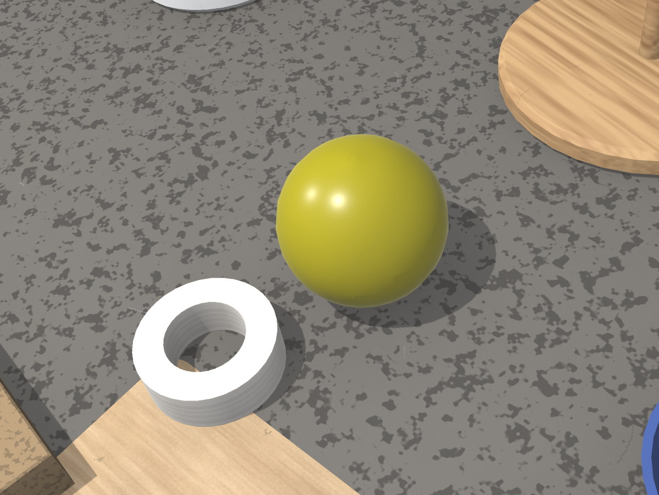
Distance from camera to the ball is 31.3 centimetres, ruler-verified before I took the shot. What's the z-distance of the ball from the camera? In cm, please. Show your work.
Depth ≈ 31.3 cm (from the question)
There's nothing to calculate: the depth is 31.3 cm.
